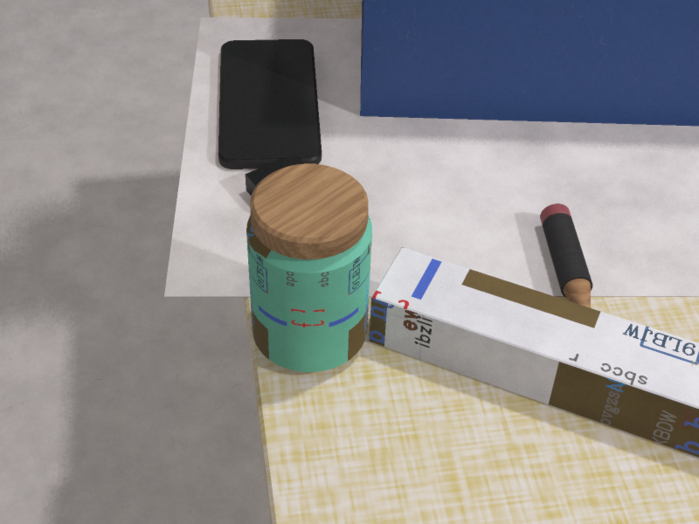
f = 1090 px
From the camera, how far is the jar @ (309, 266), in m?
0.54

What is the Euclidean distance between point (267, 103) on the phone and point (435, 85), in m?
0.117

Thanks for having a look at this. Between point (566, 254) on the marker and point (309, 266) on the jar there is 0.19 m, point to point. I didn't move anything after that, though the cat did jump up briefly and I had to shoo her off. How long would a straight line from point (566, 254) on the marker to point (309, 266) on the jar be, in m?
0.19

